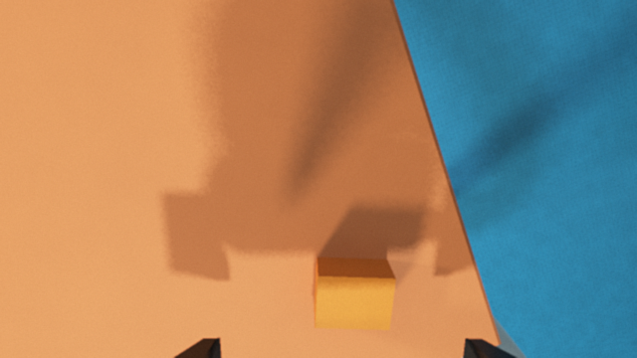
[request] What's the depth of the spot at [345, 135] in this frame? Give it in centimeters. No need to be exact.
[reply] 15
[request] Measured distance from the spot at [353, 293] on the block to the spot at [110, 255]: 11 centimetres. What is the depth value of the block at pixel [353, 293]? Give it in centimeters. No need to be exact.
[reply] 15
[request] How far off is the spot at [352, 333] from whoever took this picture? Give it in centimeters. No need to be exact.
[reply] 18
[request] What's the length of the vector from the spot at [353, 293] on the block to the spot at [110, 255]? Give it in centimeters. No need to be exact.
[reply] 11
